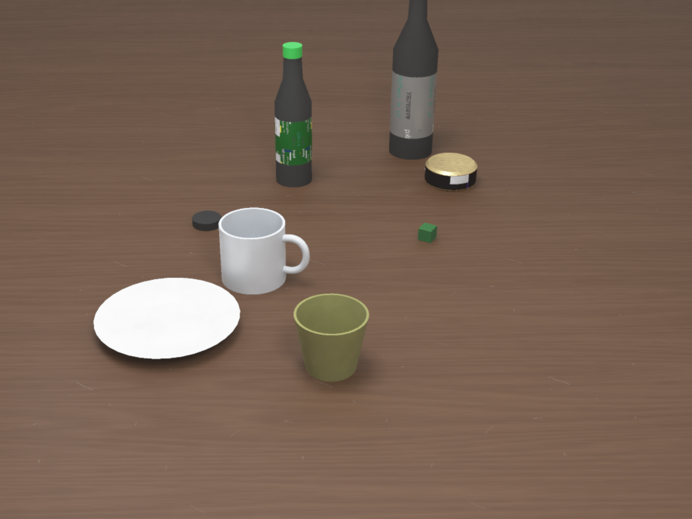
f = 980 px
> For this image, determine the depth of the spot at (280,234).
around 1.311 m
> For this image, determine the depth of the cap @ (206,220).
around 1.485 m
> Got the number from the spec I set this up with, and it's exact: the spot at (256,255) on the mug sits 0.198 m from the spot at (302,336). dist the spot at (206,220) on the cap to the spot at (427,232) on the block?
around 0.335 m
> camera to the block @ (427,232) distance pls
around 1.458 m
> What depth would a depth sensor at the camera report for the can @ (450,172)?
around 1.597 m
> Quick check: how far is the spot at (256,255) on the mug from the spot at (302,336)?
0.198 m
